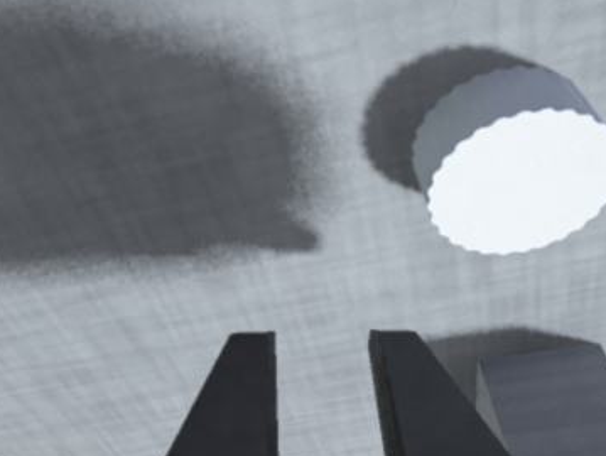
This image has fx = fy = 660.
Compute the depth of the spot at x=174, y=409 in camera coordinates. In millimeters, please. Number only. 172
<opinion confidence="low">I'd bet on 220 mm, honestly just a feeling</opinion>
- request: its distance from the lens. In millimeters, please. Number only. 172
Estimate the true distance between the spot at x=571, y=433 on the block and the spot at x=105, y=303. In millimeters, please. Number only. 105
